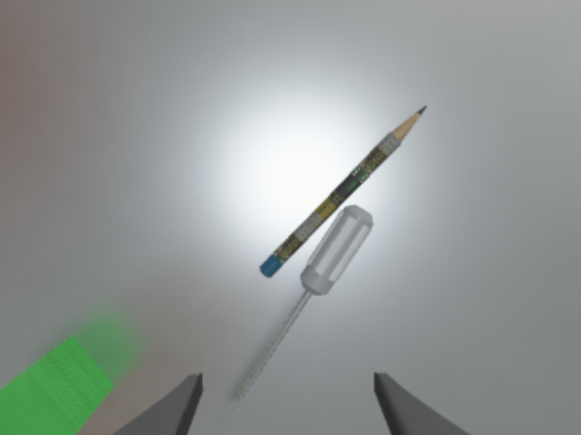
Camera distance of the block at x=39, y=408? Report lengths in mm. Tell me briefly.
177mm, roughly.
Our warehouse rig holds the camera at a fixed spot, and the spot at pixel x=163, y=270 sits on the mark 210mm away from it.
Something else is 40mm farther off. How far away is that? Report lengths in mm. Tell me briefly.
That comes to 250mm.
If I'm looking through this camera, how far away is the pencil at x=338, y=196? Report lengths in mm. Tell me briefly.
That's 196mm.
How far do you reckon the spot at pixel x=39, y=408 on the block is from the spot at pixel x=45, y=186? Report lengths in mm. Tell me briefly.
94mm
